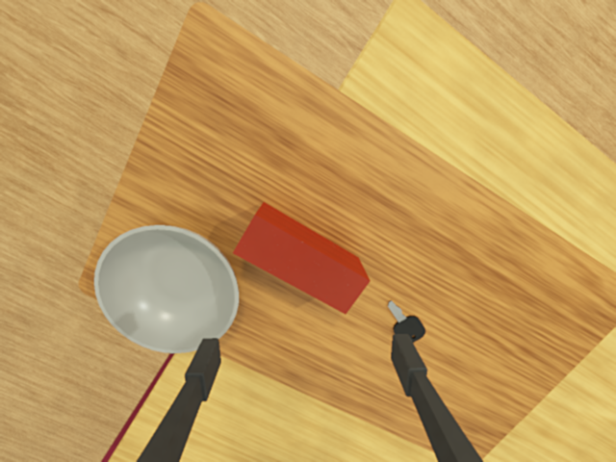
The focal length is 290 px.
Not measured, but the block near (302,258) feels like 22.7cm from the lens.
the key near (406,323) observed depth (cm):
27.8
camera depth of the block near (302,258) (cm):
21
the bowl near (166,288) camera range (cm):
26.2
